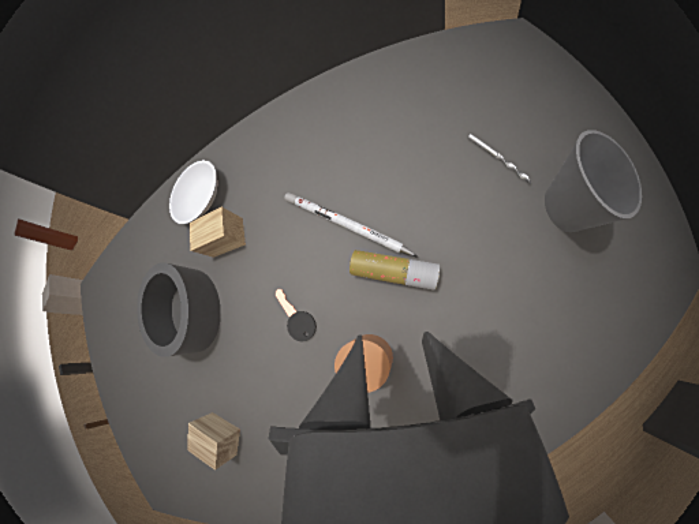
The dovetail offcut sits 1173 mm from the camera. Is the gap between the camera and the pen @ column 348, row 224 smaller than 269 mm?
yes
